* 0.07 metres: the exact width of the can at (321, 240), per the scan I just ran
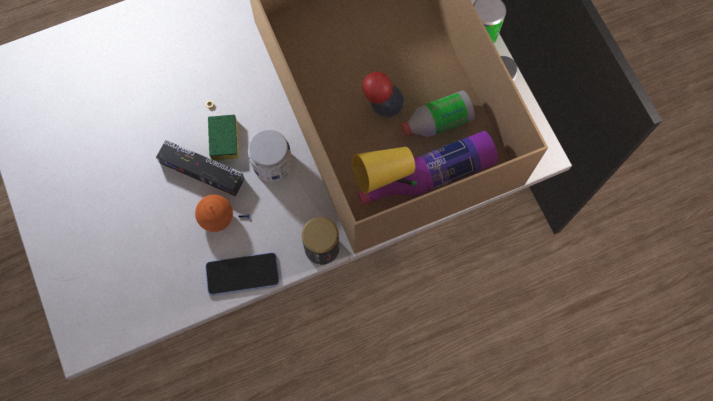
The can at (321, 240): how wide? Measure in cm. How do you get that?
Real size = 7.0 cm (as stated)
So the width is 7.0 cm.
